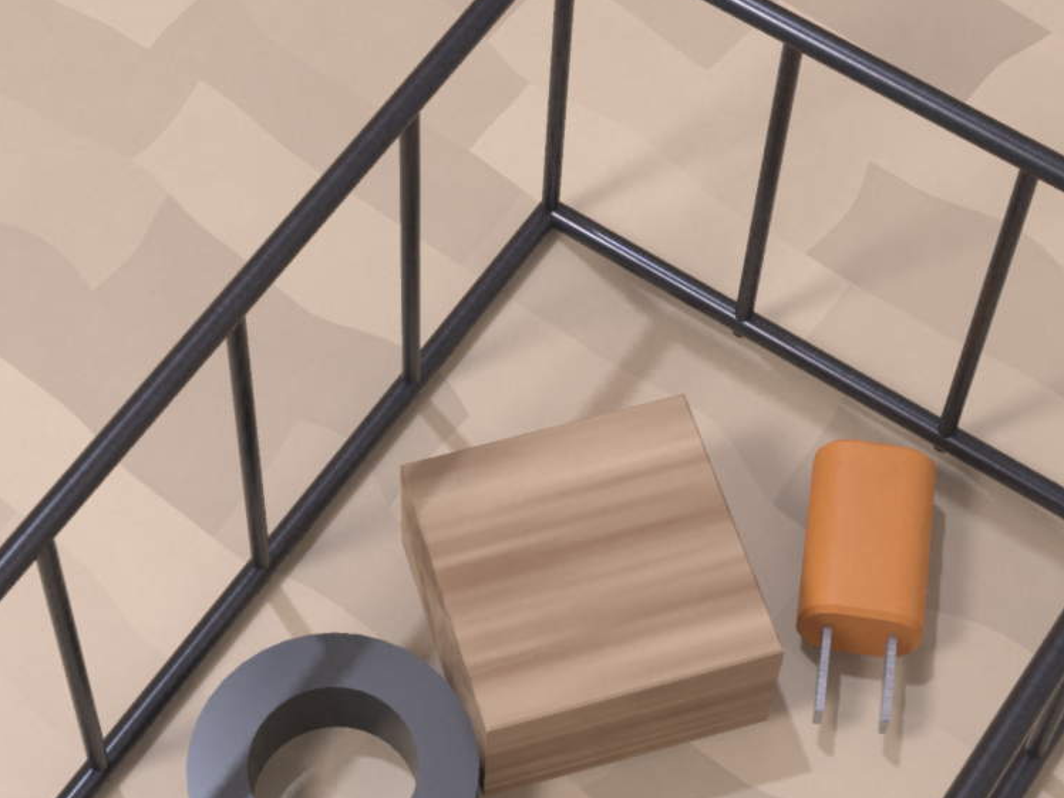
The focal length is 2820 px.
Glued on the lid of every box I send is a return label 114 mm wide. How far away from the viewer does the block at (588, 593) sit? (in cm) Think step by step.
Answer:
True size ~ 6.2 cm
Opposite edges: (433, 634), (744, 549)
Size in pixels = sqrt((744 - 433)**2 + (634 - 549)**2) = 322 px
Distance from the camera = focal length * true size / size in pixels = 2820 * 6.2 / 322 = 54.3 cm
